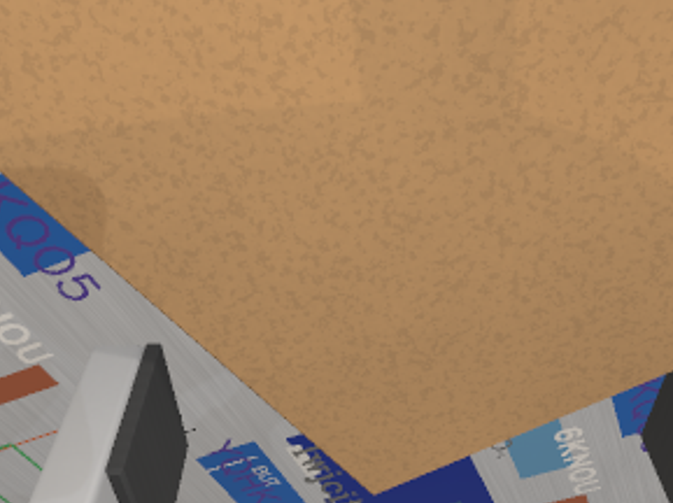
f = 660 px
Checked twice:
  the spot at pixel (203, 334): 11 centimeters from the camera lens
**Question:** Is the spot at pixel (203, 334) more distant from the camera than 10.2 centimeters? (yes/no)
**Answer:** Yes

